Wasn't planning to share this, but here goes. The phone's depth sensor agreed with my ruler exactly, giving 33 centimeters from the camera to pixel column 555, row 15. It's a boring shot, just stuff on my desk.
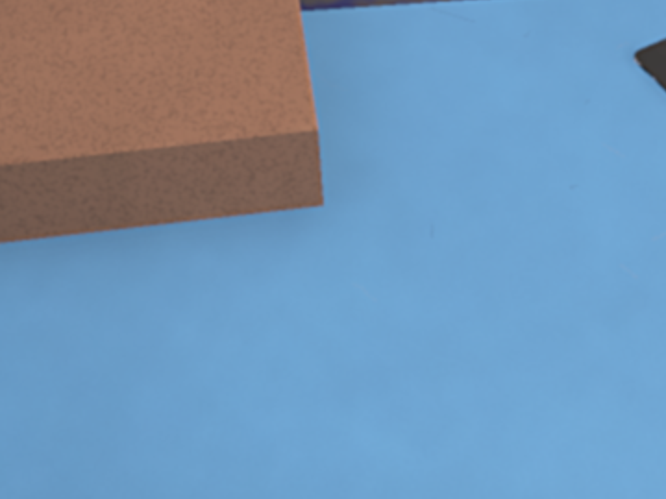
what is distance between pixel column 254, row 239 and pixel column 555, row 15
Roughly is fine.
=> approximately 14 centimeters
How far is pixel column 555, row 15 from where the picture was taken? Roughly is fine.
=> 33 centimeters
